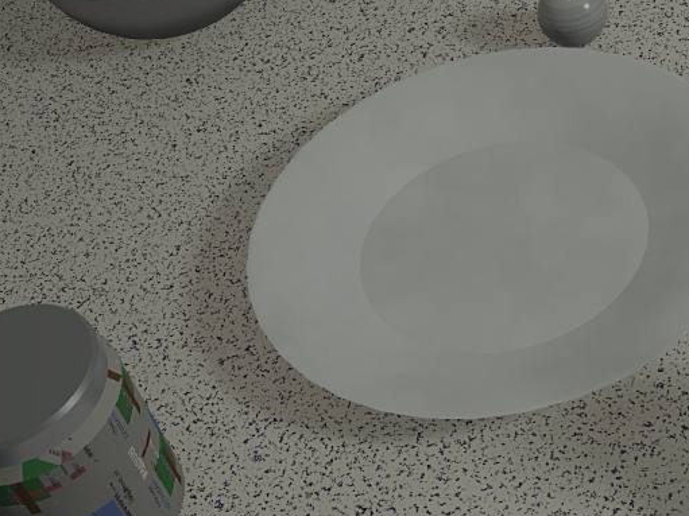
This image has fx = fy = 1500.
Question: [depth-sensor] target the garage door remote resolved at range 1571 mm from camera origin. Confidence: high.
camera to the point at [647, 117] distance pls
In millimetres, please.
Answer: 772 mm from the camera.

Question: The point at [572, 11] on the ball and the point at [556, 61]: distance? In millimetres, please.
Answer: About 32 mm, straight-line.

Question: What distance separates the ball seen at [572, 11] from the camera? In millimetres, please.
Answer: 822 mm, roughly.

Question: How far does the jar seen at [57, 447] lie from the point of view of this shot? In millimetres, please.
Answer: I'd say 614 mm.

